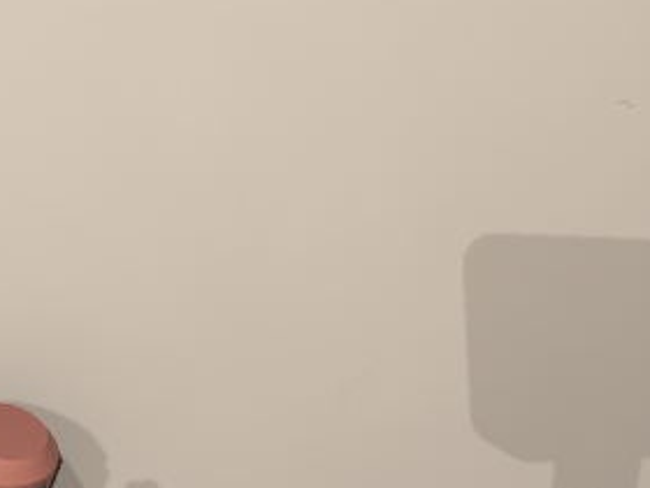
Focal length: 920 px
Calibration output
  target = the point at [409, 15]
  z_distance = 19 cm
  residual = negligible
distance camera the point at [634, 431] 27.2 cm.
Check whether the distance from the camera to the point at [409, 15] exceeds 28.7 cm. No.
